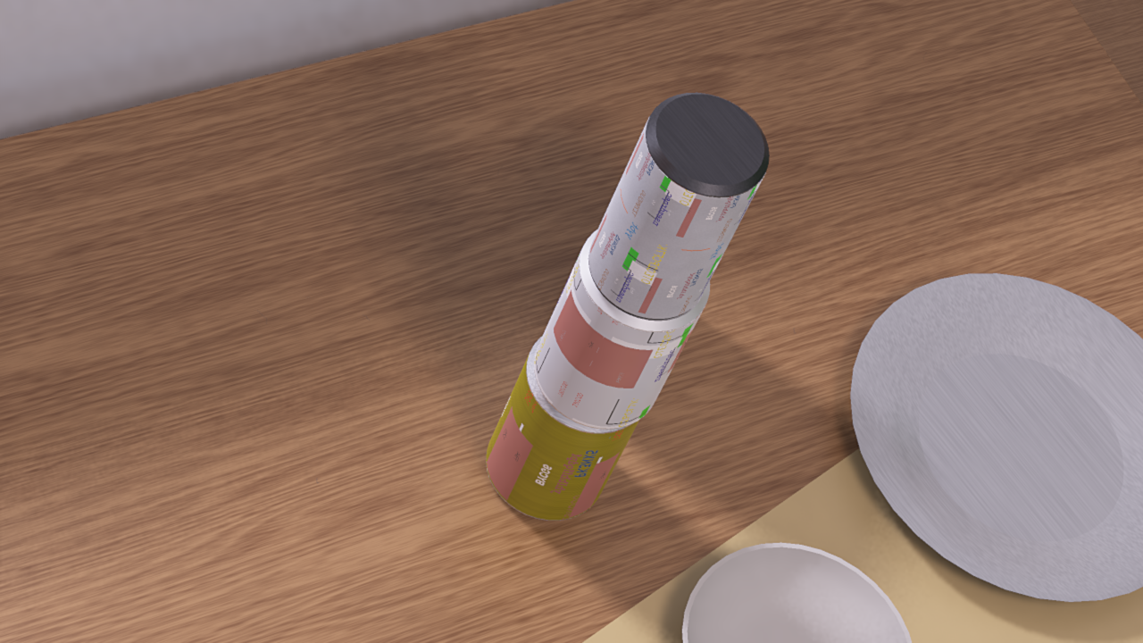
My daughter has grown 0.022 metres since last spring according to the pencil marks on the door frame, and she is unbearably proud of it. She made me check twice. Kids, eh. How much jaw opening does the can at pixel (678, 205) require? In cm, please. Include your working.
Depth: about 151.2 cm
Edge pixels: (621, 178), (733, 234)
Apparent span = sqrt((733 - 621)^2 + (234 - 178)^2) = 125 px
Focal length: about 2920 px
True span = depth * apparent span / focal length = 151.2 * 125 / 2920 = 6.5 cm
